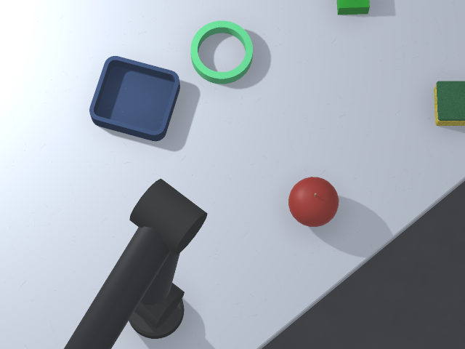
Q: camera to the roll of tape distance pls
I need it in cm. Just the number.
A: 203
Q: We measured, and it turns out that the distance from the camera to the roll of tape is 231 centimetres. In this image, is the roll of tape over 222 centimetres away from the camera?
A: Yes.
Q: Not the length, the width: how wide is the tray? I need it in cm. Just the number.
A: 14
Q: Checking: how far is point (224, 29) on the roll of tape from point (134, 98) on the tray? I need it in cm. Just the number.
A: 20
